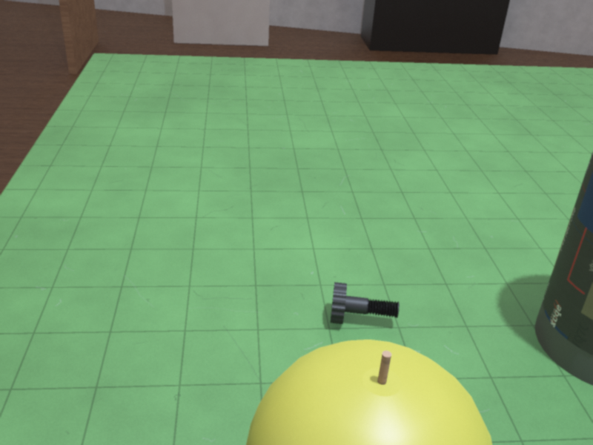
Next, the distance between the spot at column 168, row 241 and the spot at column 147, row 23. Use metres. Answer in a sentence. Going straight from the spot at column 168, row 241 to the spot at column 147, row 23 covers 3.384 m.
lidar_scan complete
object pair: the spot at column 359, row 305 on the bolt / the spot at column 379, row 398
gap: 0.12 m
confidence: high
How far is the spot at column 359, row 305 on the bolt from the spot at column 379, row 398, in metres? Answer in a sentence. From the spot at column 359, row 305 on the bolt to the spot at column 379, row 398 it is 0.12 m.
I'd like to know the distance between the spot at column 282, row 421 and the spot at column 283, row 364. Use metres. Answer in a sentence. As the crow flies, the spot at column 282, row 421 to the spot at column 283, row 364 is 0.098 m.
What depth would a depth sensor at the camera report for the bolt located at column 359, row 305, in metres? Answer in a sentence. The depth of the bolt located at column 359, row 305 is 0.279 m.
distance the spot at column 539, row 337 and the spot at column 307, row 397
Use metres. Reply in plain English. Straight-line distance, the spot at column 539, row 337 to the spot at column 307, row 397: 0.16 m.
